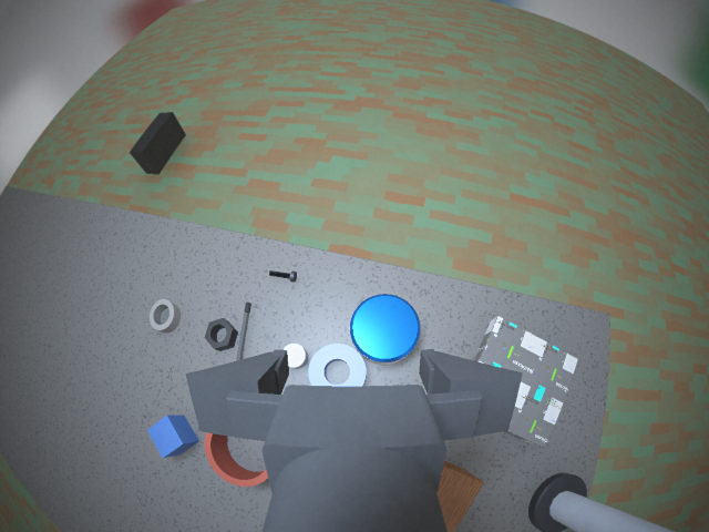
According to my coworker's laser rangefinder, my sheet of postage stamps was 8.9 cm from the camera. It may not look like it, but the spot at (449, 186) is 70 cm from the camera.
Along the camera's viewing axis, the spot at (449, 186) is 70 cm out.
